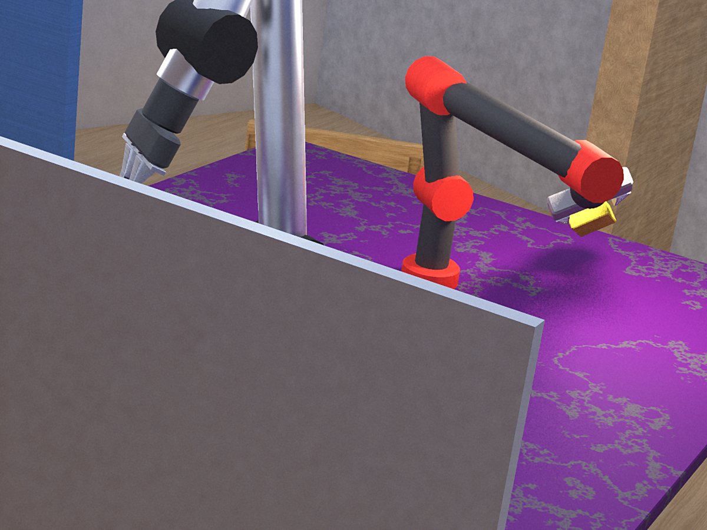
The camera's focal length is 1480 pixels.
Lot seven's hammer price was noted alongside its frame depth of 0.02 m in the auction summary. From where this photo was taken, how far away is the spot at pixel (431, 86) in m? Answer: 2.31
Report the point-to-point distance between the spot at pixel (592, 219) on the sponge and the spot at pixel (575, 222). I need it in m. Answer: 0.03
